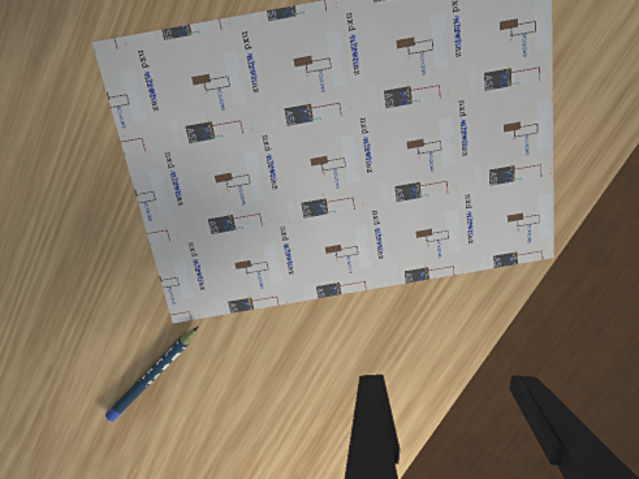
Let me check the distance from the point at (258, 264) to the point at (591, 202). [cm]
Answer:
25.1
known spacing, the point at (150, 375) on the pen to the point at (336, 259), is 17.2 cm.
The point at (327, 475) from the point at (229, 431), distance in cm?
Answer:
9.8
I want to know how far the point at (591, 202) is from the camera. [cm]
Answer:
42.9
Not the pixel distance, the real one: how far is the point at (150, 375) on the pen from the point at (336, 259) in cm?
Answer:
17.2
